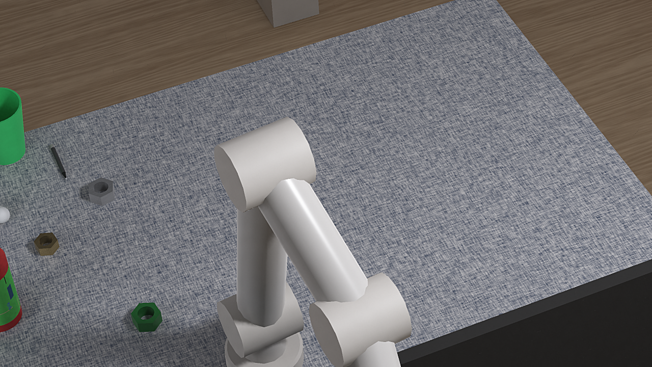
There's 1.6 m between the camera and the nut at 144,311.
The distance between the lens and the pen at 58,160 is 1.8 m.
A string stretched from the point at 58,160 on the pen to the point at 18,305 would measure 0.2 m.
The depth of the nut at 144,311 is 1.6 m.
